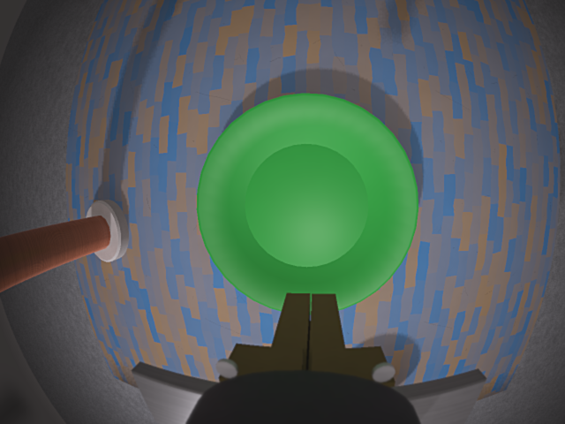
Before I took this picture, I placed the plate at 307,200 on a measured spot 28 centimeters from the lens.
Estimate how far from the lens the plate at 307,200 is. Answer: 28 centimeters
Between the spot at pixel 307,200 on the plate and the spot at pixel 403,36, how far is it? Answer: 25.9 centimeters
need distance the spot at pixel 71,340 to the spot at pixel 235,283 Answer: 244.9 centimeters
